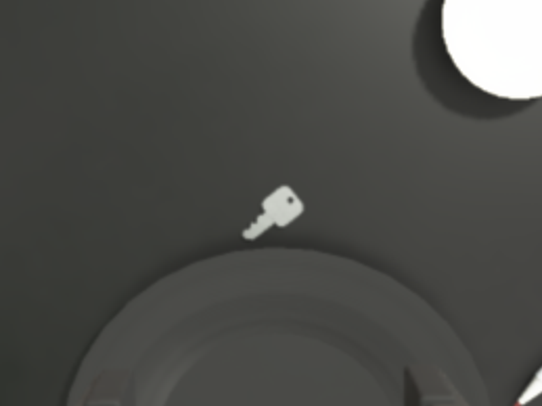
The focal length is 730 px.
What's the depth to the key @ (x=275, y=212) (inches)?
16.4
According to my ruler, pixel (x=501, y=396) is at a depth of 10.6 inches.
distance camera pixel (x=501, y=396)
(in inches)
10.6
